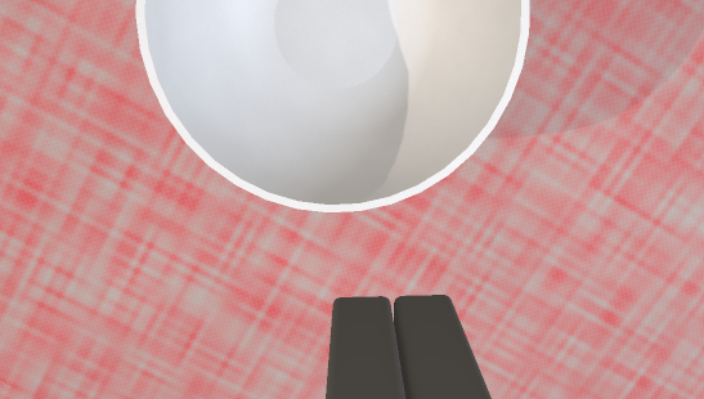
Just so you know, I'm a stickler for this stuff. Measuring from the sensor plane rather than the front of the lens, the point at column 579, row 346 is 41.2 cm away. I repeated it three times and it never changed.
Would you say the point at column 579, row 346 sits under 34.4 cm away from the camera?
No.

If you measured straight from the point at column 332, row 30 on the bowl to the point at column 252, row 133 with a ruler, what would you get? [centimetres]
7.7 cm.

